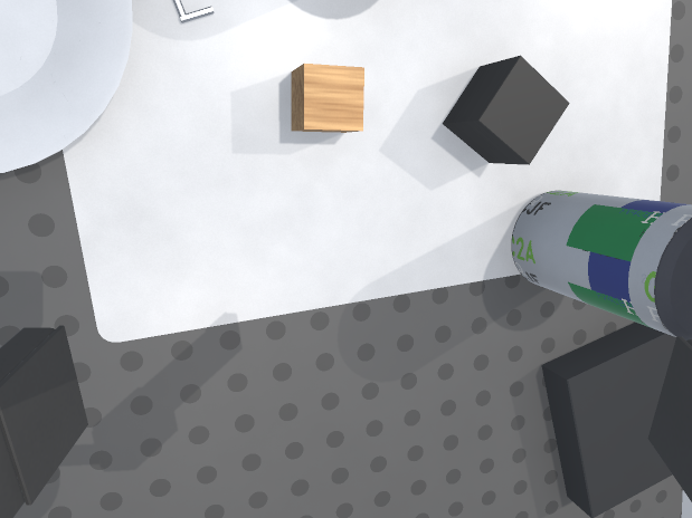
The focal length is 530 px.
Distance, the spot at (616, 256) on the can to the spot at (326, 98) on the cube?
16.7 cm
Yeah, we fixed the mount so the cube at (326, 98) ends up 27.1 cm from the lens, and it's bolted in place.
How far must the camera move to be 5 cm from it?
22.1 cm
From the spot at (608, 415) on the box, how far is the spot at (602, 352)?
4.5 cm
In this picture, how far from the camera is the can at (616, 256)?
27 cm
